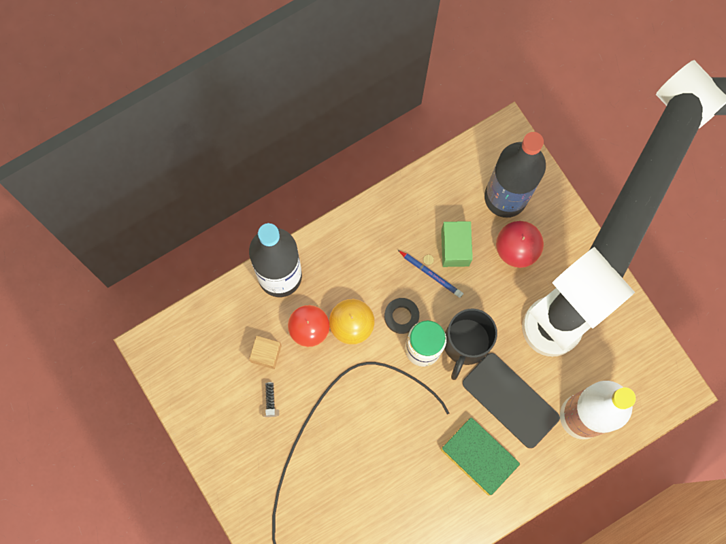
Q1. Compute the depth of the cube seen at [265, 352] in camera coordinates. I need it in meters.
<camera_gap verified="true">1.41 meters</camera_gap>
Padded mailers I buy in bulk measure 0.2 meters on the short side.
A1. 1.41

